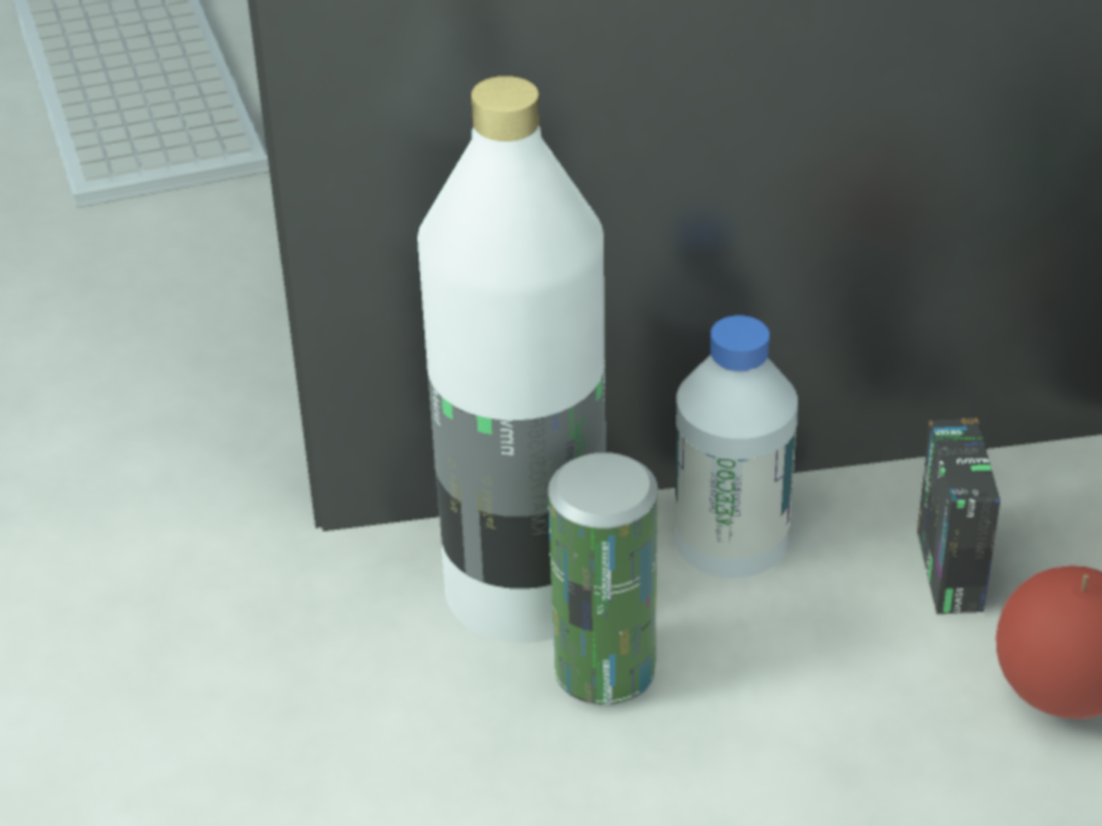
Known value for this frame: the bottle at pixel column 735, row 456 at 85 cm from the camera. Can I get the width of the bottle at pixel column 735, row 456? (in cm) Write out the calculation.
Distance ≈ 85.0 cm (from the question)
Endpoints: (677, 446), (794, 448)
Size in the image = sqrt((794 - 677)^2 + (448 - 446)^2) = 117 px
Focal length ≈ 2210 px
Real size = distance * size in the image / focal length = 85.0 * 117 / 2210 = 4.5 cm
